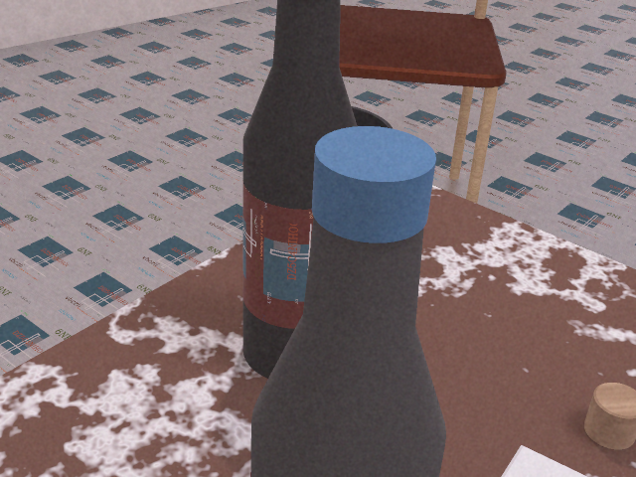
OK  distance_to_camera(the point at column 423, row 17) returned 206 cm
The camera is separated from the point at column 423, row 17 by 206 cm.
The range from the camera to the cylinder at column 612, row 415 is 42.5 cm.
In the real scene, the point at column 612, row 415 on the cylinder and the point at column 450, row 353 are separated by 10.3 cm, point to point.
